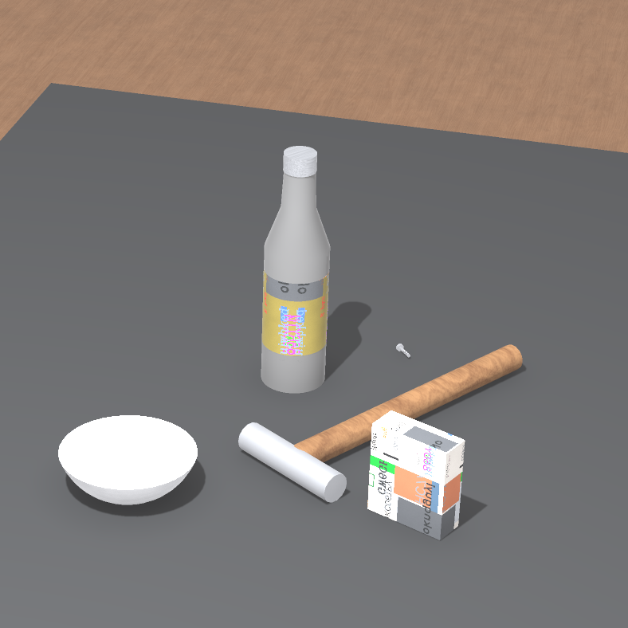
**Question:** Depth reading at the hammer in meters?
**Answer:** It's about 1.94 metres away.

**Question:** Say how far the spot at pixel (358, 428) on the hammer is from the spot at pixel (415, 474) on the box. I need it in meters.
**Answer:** I'd say 0.13 metres.

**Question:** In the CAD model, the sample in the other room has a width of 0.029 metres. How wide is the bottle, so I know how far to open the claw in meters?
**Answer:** Approximately 0.06 metres.

